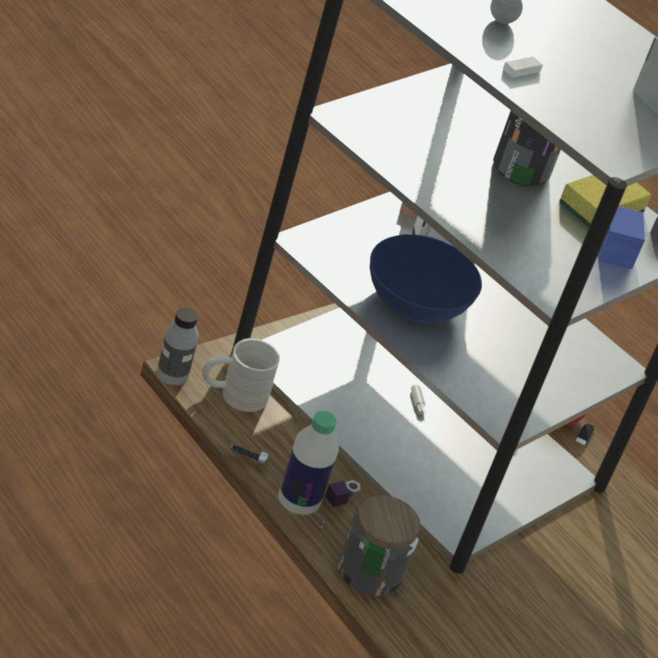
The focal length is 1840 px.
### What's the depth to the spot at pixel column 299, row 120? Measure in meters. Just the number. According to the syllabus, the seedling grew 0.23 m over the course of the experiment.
2.35

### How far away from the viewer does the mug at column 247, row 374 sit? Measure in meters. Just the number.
2.5

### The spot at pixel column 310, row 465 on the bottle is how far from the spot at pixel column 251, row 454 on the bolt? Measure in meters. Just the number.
0.13

